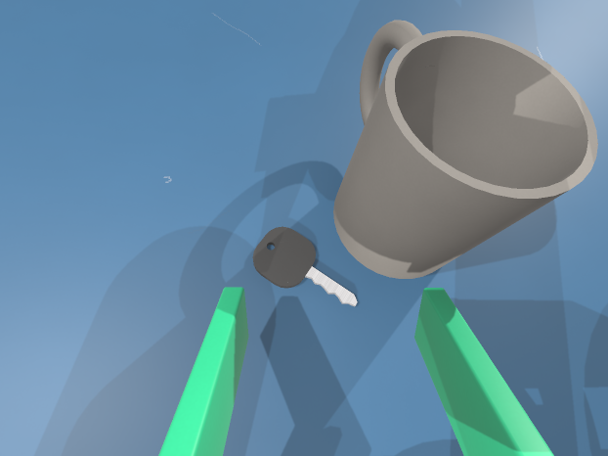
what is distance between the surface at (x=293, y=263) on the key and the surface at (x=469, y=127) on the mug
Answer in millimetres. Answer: roughly 99 mm
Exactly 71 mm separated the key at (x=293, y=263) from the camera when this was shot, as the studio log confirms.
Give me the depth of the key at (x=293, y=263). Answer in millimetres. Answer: 71 mm
